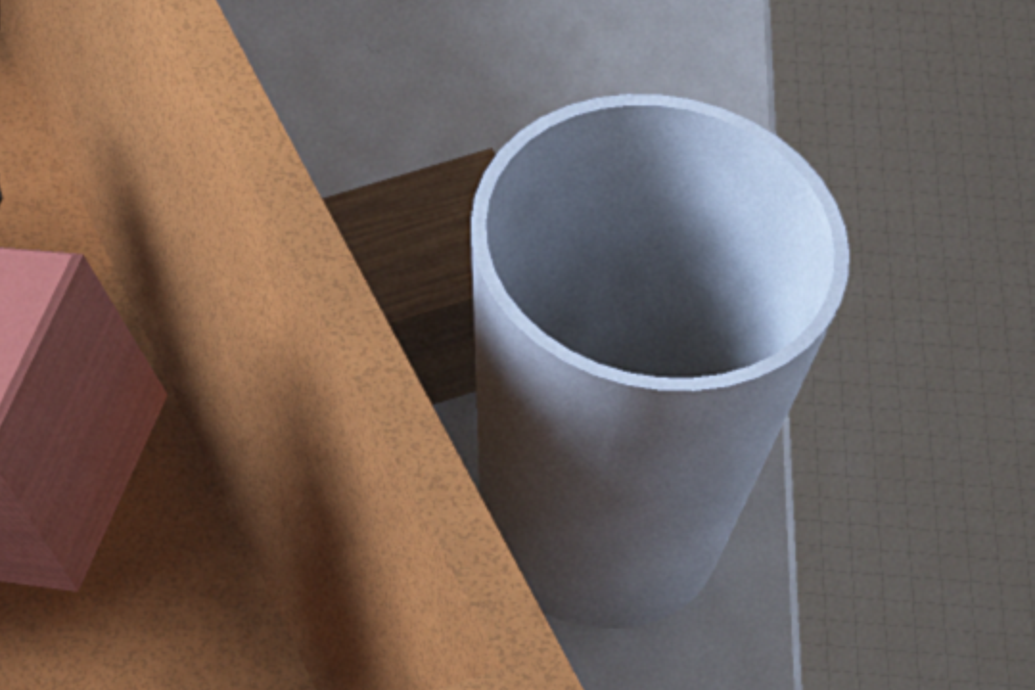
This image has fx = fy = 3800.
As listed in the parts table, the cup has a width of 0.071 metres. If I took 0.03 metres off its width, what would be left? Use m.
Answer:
0.041 metres
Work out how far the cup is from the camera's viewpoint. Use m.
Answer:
0.849 metres
